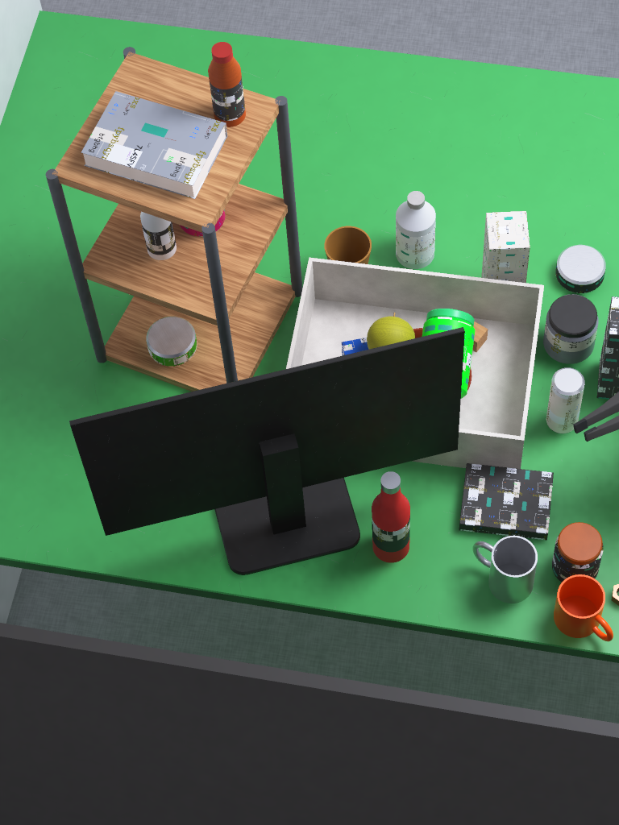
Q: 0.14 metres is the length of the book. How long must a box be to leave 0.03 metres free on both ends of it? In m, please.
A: 0.2
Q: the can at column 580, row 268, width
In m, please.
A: 0.06
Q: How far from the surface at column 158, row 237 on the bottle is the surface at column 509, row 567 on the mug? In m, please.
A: 0.58
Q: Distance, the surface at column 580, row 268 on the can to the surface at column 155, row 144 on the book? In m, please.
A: 0.65
